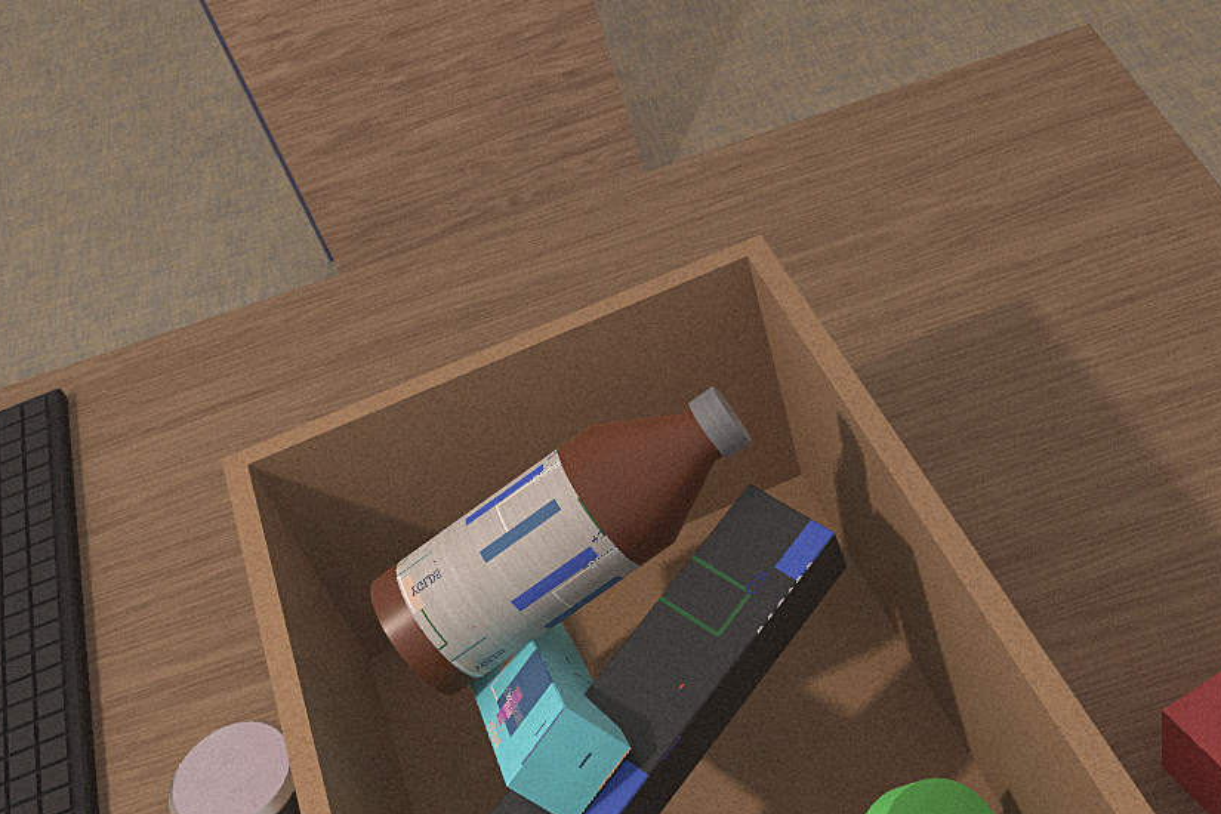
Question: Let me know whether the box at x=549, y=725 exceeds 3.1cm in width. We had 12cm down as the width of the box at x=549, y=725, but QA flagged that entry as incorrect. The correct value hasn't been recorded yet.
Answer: yes

